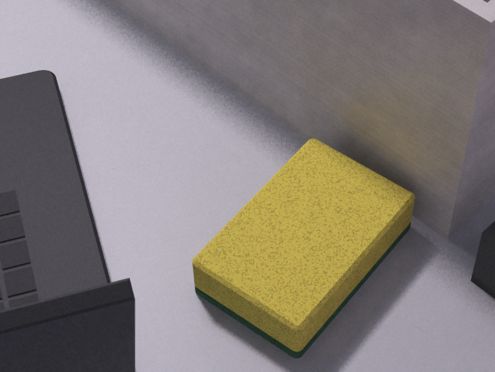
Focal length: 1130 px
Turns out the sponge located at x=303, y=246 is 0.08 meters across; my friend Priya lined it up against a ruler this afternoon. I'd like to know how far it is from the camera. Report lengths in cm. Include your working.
Real span ≈ 8.0 cm (your figure)
Endpoints: (251, 198), (358, 289)
Span in pixels = √((358 - 251)² + (289 - 198)²) = 140 px
Depth = focal length × real span / span in pixels = 1130 × 8.0 / 140 = 64.6 cm
